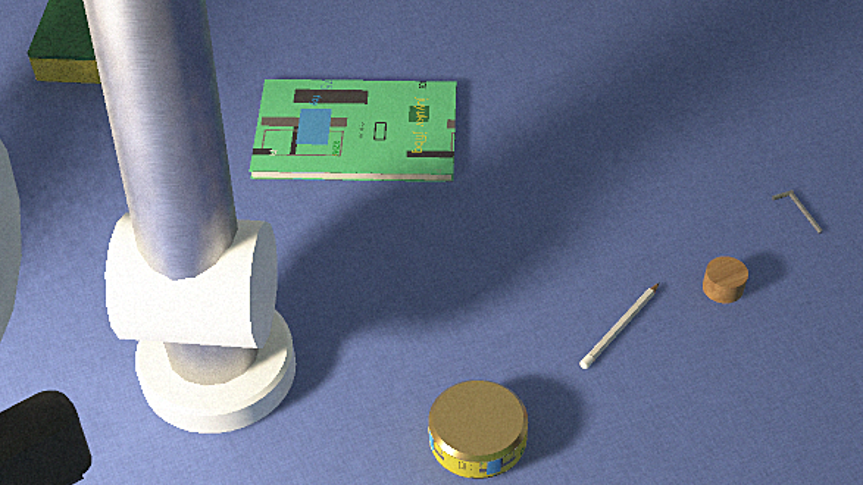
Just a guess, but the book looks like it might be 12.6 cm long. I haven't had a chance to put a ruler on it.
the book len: 20.7 cm
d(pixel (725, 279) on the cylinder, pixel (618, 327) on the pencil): 11.3 cm
